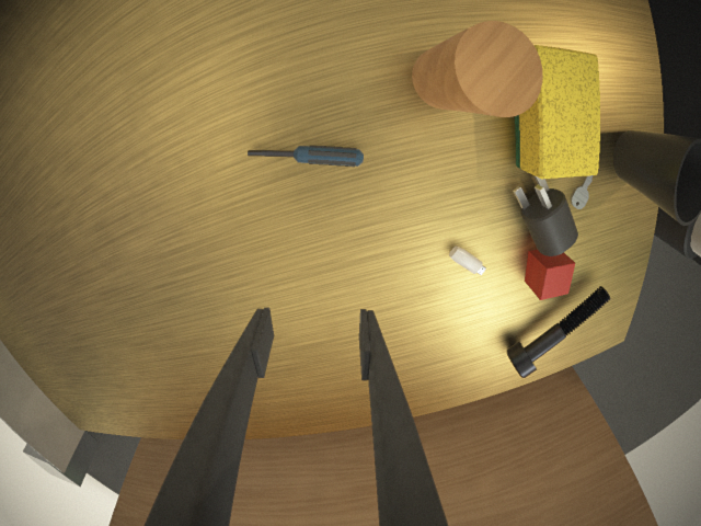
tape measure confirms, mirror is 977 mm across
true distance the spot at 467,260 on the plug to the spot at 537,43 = 183 mm
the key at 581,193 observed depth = 215 mm
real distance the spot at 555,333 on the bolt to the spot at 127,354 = 482 mm
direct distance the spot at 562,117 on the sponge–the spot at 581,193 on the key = 92 mm
